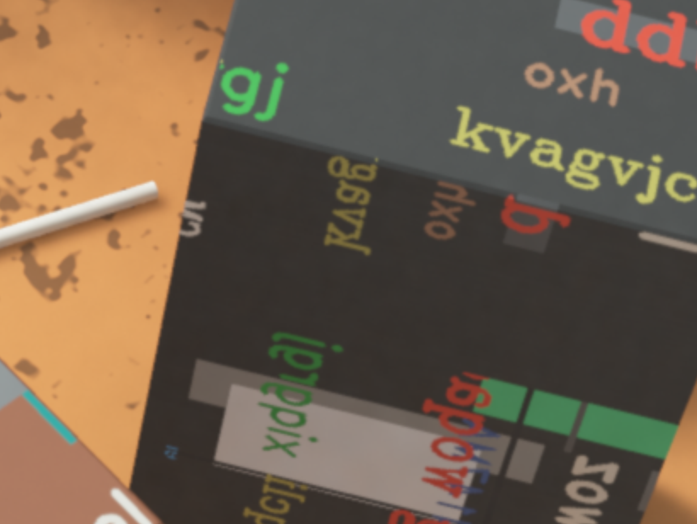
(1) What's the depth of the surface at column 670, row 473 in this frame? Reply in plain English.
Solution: 35.5 inches from the camera.
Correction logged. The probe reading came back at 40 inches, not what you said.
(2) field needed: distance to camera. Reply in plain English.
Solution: The stated value is 40 inches.
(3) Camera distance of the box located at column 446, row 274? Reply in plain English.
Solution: The depth is 33.4 inches.
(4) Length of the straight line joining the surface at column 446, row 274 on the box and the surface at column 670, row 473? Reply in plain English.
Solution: Straight line: 7.3 inches.
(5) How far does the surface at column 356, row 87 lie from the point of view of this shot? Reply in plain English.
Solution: The camera is 32.7 inches from the surface at column 356, row 87.
